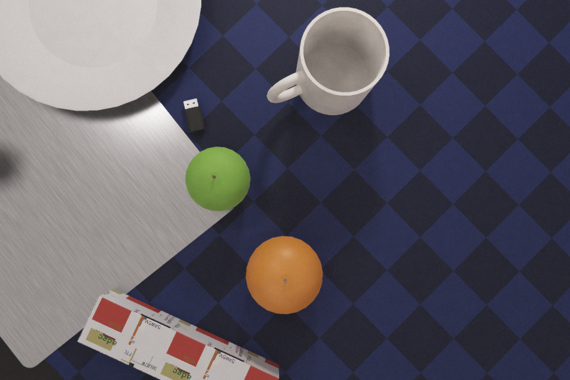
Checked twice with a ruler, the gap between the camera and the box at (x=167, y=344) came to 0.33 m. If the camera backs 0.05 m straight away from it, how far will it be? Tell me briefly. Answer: That would be 0.38 m.
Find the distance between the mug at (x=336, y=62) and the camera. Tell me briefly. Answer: The distance between the lens and the mug at (x=336, y=62) is 0.37 m.
